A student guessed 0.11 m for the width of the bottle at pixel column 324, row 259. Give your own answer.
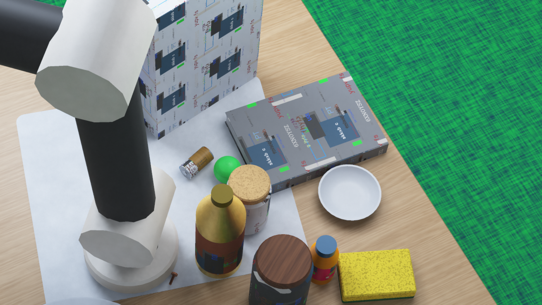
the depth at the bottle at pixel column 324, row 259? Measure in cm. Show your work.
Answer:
True size ≈ 3.5 cm
Endpoints: (312, 260), (337, 259)
Size in pixels = √((337 - 312)² + (260 - 259)²) = 25 px
Focal length ≈ 1180 px
Depth = focal length · true size / size in pixels = 1180 · 3.5 / 25 = 165.2 cm
